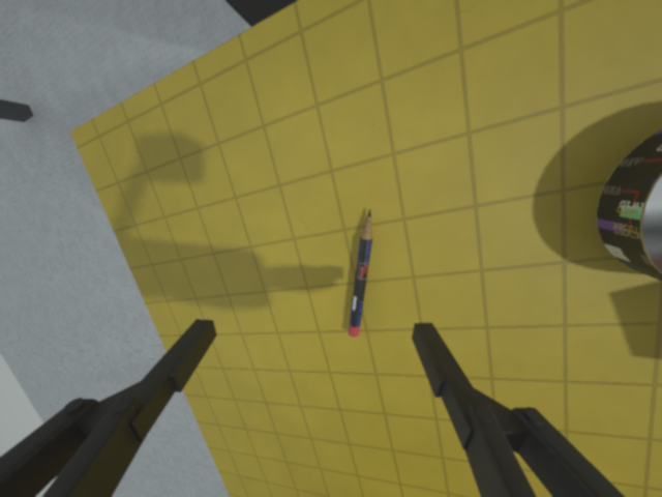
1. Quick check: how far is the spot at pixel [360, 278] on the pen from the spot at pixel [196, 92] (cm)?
Roughly 19 cm.
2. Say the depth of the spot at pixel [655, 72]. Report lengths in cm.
Roughly 10.9 cm.
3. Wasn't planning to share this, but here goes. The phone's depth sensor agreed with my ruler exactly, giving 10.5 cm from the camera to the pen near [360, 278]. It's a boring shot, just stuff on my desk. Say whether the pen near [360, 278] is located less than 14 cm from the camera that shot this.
Yes.
